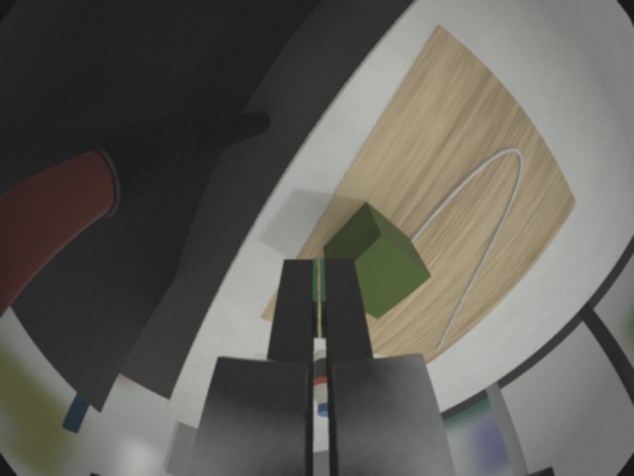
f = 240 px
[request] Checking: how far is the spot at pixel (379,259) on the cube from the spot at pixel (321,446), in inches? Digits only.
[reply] 43.7
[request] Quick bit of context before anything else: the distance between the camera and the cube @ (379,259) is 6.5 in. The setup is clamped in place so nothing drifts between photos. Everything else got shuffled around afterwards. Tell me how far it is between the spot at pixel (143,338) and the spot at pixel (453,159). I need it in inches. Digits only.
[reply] 105
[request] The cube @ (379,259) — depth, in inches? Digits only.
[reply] 6.5
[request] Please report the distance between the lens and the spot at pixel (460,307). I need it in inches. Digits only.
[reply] 11.1
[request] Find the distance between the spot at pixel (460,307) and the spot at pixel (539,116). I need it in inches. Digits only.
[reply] 10.4
